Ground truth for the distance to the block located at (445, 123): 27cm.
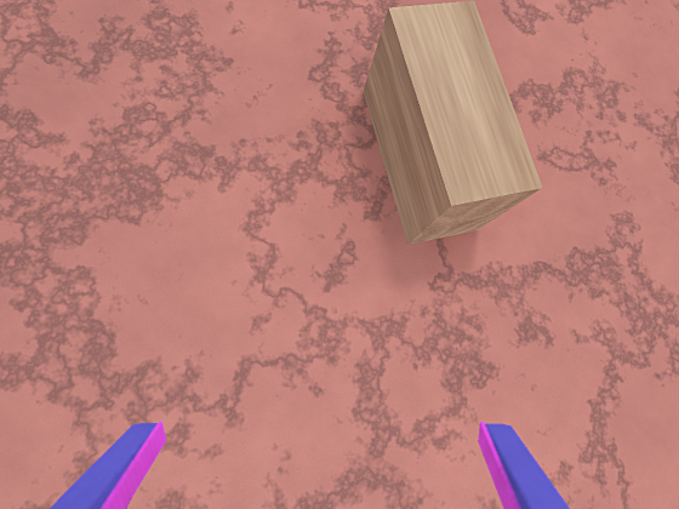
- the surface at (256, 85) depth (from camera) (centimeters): 36.3
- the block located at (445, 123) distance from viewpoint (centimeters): 27
